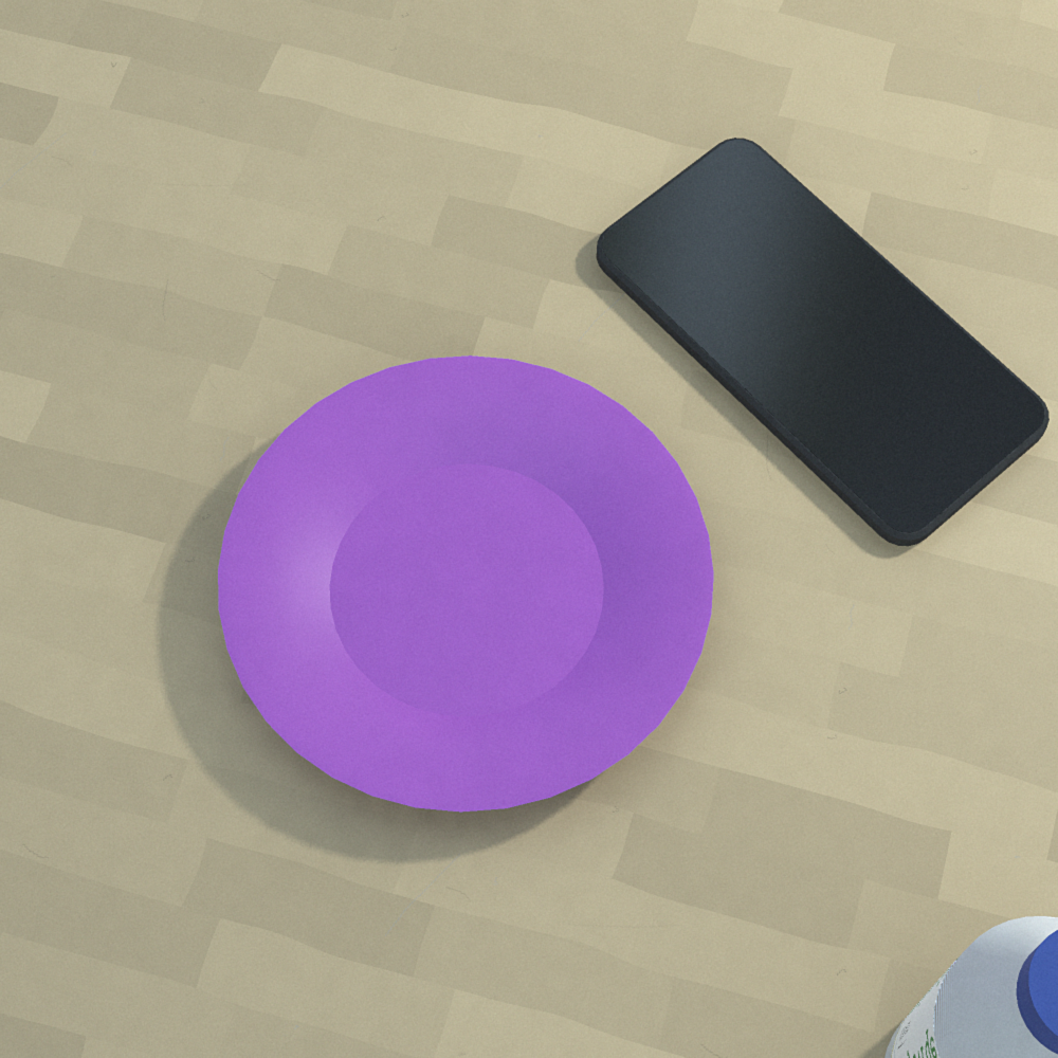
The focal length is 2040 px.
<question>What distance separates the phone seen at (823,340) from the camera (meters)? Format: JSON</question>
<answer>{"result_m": 0.697}</answer>
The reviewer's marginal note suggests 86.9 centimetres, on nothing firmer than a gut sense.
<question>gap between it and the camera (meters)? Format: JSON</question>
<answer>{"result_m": 0.697}</answer>
